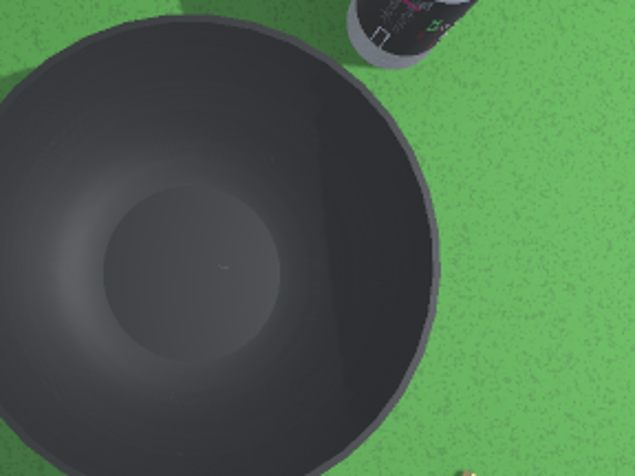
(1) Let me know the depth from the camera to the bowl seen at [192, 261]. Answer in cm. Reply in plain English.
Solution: 29.1 centimetres or so.
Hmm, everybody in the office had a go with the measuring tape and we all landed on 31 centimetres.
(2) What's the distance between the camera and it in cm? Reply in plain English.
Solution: No need to estimate: it's 31 centimetres.
